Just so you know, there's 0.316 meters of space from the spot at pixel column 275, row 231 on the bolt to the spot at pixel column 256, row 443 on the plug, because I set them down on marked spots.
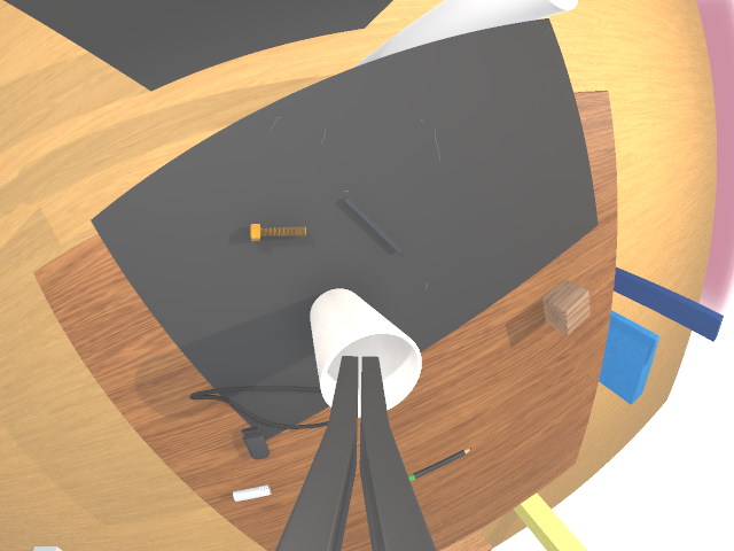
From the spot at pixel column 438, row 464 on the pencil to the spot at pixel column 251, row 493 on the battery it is 0.371 meters.
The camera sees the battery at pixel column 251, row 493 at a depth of 0.479 meters.
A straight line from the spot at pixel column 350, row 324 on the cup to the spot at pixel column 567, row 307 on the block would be 0.407 meters long.
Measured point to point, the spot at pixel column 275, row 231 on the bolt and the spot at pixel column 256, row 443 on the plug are 0.316 meters apart.
